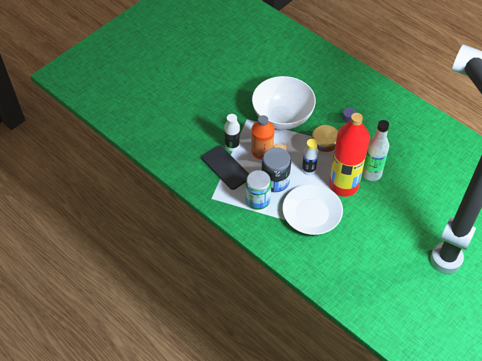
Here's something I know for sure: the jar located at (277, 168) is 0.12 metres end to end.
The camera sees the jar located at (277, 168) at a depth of 1.88 metres.
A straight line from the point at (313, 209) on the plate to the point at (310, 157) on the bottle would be 0.14 metres long.
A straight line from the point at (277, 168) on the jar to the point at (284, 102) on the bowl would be 0.33 metres long.
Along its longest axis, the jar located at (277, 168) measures 0.12 metres.
